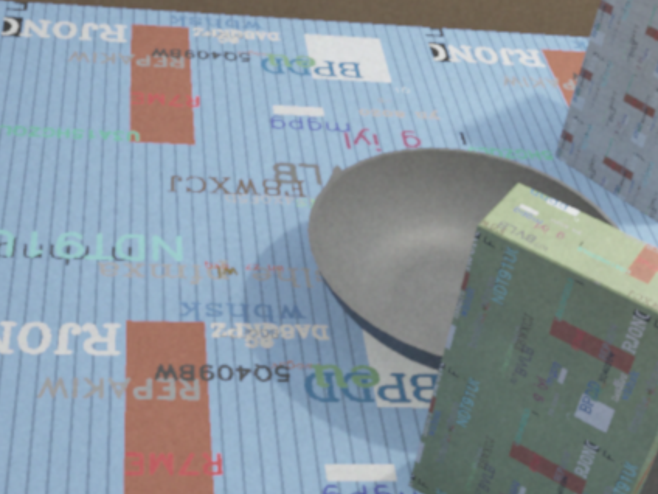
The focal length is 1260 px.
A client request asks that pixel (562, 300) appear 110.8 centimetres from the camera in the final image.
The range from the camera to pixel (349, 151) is 85.1 centimetres.
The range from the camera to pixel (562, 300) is 52.4 centimetres.
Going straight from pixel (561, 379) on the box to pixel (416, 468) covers 10.9 centimetres.
